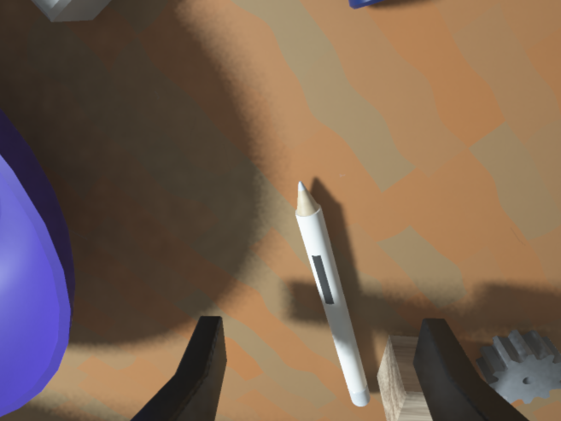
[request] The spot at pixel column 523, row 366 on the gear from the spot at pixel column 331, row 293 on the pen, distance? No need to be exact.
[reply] Roughly 4 inches.
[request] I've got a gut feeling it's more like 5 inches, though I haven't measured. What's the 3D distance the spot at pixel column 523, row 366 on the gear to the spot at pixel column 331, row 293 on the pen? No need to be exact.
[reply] Roughly 4 inches.
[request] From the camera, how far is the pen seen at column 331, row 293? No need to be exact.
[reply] Looks like 6 inches.
